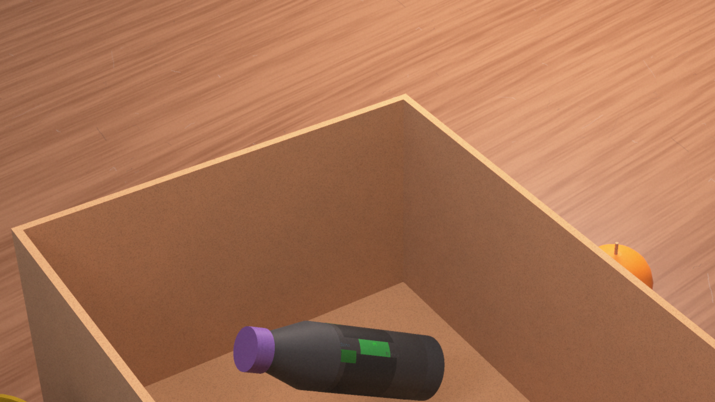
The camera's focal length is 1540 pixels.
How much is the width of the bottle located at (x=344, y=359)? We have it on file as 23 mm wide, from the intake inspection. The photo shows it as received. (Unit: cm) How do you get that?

True size = 2.3 cm (as stated)
Answer: 2.3 cm
